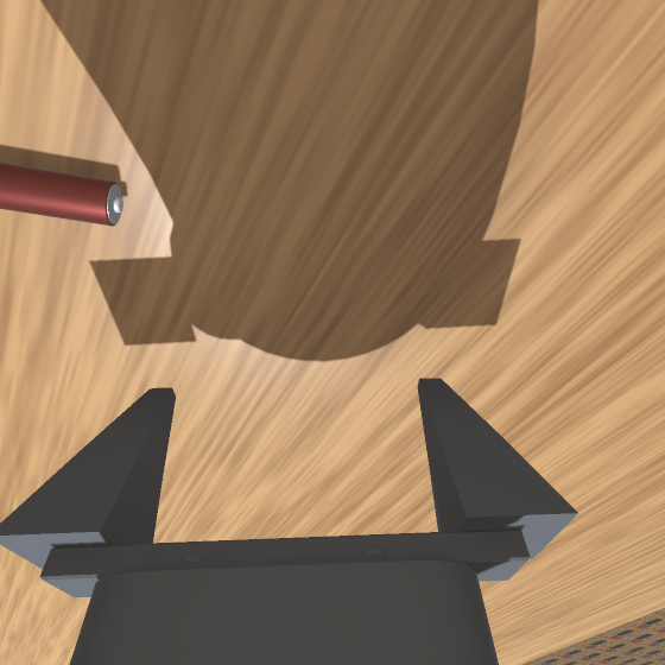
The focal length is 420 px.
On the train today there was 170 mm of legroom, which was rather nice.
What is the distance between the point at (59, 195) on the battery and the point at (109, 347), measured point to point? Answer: 55 mm
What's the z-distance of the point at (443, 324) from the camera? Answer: 137 mm
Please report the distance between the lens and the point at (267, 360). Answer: 143 mm
